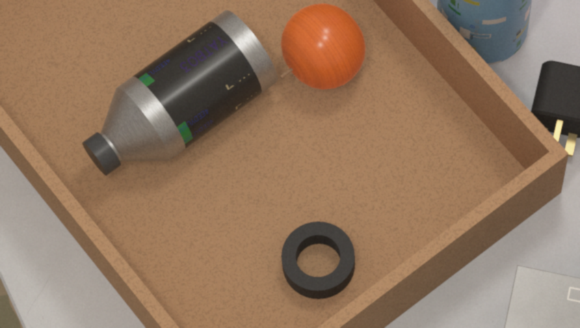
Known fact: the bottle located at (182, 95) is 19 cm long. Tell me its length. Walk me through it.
Physical size = 19.0 cm (your figure)
There's nothing to calculate: the length is 19.0 cm.
